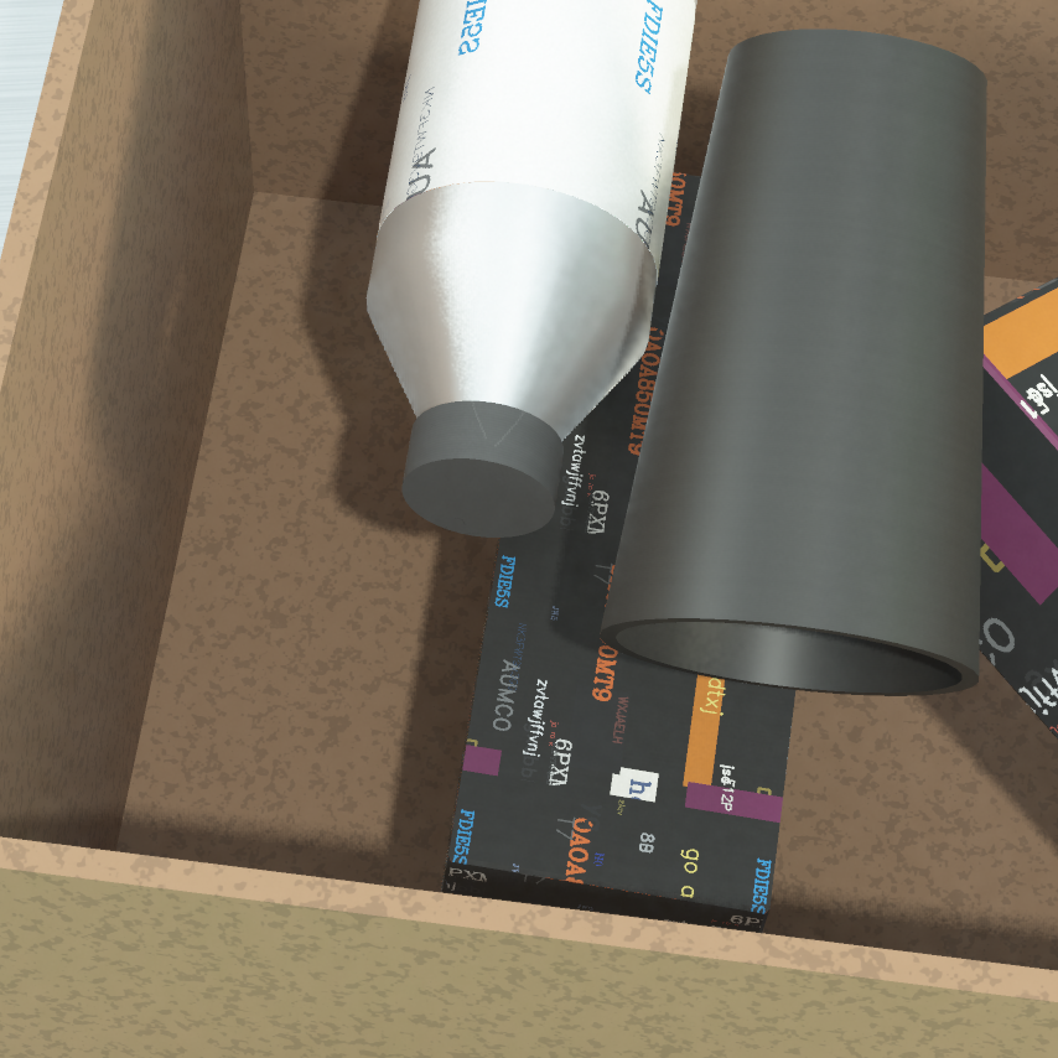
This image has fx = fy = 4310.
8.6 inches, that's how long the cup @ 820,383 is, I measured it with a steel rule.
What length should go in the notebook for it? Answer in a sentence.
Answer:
The longest visible dimension of the cup @ 820,383 is 8.6 inches.
